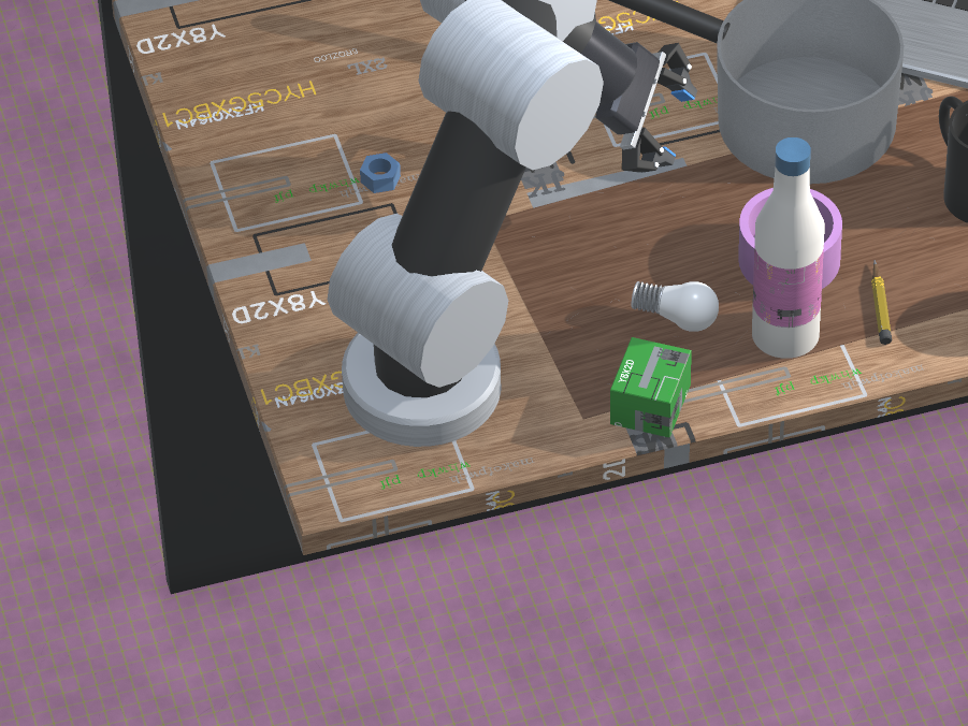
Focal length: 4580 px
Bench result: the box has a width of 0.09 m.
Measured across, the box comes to 0.09 m.
